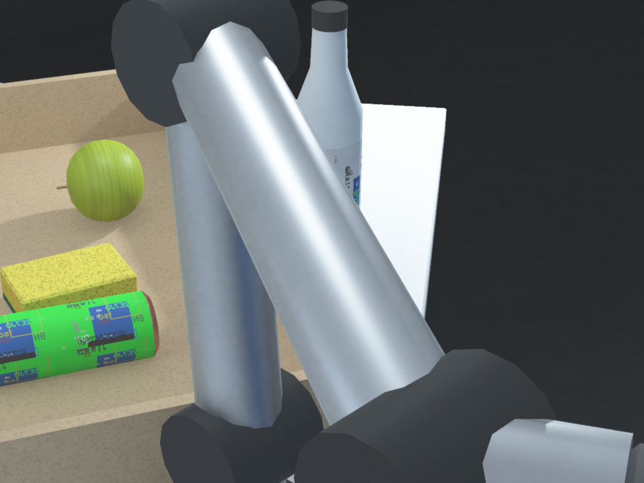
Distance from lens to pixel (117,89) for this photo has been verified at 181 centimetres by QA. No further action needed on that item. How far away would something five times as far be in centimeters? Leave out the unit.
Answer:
905
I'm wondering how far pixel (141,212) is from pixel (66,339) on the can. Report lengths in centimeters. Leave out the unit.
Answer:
36.7
